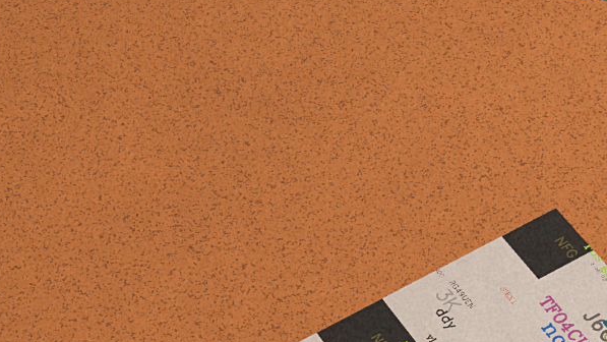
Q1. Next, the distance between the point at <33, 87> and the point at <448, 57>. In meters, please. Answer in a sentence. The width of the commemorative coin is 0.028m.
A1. The 3D distance between the point at <33, 87> and the point at <448, 57> comes to 0.175 metres.

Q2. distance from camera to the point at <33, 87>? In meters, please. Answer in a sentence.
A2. In camera coordinates, the point at <33, 87> has a depth of 0.849 metres.

